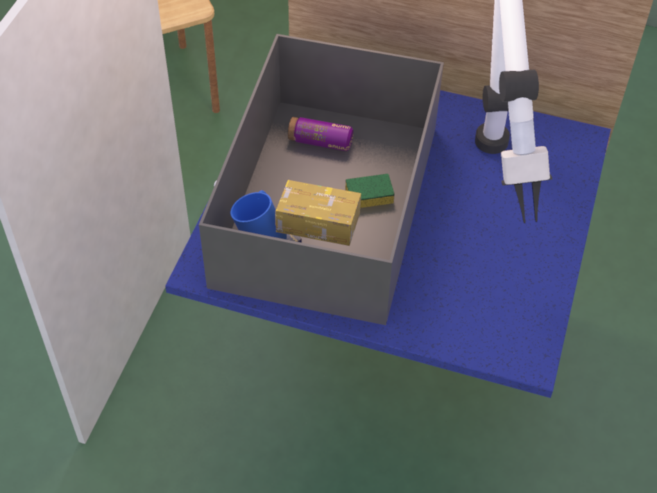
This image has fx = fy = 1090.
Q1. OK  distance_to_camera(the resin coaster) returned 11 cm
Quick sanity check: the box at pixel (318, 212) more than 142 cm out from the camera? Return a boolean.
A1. true

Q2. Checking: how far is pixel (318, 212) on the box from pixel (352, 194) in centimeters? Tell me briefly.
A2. As the crow flies, pixel (318, 212) on the box to pixel (352, 194) is 9 cm.

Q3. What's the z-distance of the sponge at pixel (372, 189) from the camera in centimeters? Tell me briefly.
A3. The distance from the camera to the sponge at pixel (372, 189) is 252 cm.

